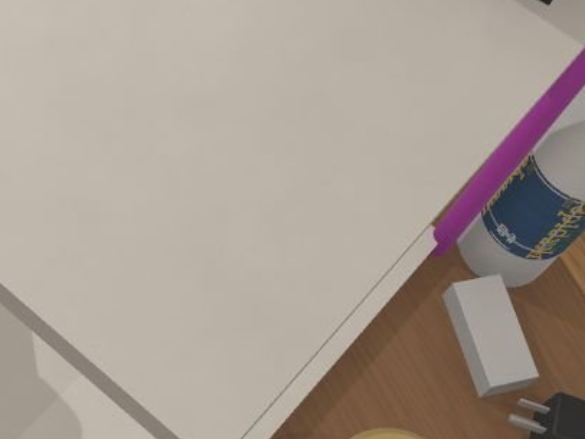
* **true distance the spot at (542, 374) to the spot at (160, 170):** 17.4 inches
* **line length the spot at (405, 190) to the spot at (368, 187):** 0.5 inches
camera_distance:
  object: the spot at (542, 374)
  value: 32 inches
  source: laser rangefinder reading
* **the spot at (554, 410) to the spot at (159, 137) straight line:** 15.7 inches
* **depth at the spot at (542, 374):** 32 inches
